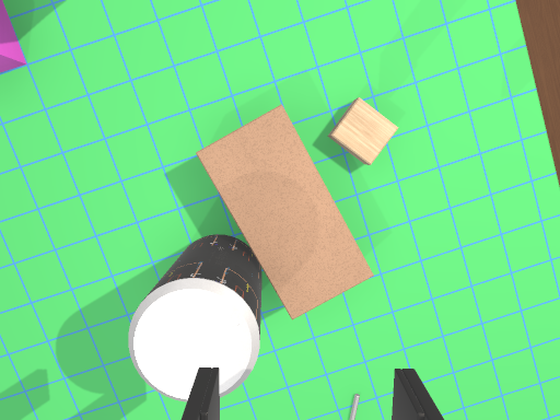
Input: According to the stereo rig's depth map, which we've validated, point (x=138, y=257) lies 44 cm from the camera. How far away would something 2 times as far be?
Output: That comes to 88 cm.
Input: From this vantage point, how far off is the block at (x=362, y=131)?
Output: It's 40.4 cm away.
